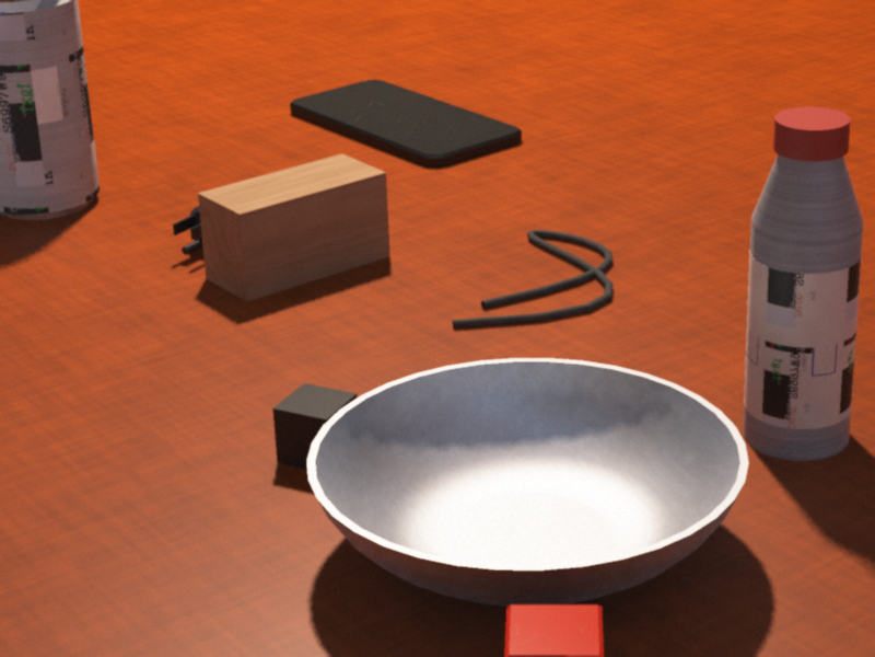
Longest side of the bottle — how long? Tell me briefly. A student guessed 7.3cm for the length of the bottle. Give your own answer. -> Somewhere around 14.9cm.
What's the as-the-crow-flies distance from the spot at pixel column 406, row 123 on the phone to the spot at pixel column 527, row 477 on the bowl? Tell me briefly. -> Looks like 46.8cm.
